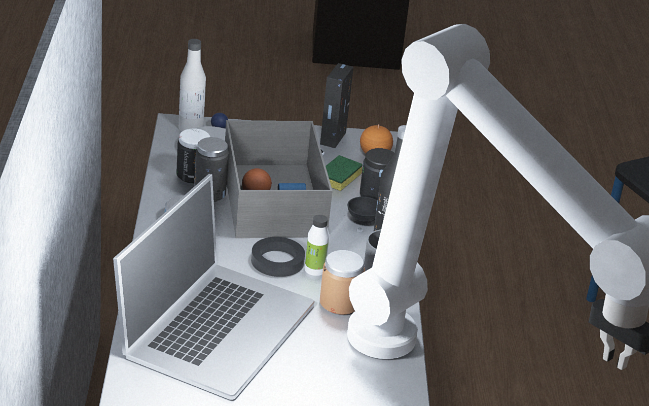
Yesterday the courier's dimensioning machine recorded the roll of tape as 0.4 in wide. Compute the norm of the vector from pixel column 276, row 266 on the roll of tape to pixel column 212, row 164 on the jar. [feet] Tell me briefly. About 1 ft.
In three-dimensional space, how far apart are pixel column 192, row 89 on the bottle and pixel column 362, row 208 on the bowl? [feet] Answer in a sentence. My estimate is 1.7 ft.
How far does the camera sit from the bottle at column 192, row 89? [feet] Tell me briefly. About 10.7 ft from the camera.
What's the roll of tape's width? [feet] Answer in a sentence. That 0.4 in doesn't fit this picture. I'd estimate 0.4 ft.
